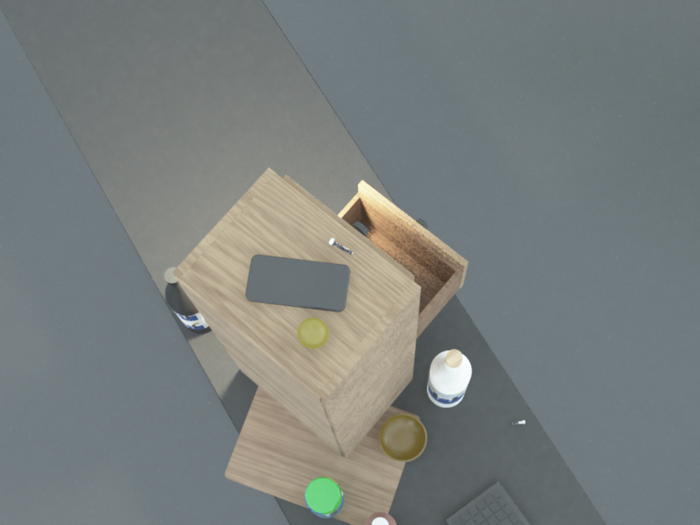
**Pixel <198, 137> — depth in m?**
Roughly 2.3 meters.

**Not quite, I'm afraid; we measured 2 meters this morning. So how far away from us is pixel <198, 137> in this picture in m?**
2 meters.

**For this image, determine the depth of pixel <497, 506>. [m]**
Roughly 1.8 meters.

